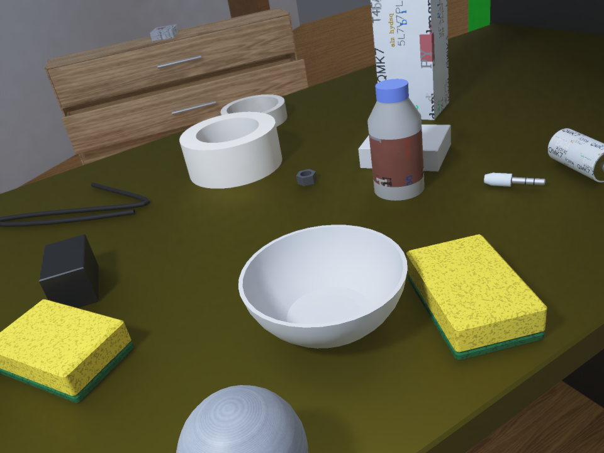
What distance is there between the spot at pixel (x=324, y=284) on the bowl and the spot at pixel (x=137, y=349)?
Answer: 15 cm
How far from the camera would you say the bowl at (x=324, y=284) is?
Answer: 43.6 cm
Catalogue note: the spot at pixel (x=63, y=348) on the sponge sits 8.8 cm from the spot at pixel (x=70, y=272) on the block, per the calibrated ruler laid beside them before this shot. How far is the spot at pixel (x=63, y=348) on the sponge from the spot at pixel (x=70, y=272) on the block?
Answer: 8.8 cm
